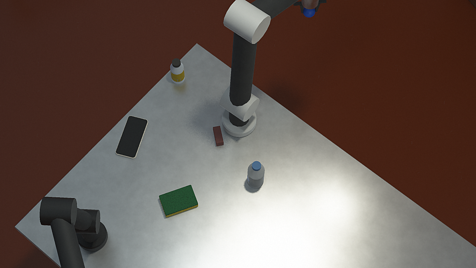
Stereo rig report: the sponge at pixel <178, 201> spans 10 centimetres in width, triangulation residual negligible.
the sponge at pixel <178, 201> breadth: 10 centimetres.
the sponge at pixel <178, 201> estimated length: 15 centimetres.
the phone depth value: 363 centimetres.
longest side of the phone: 20 centimetres.
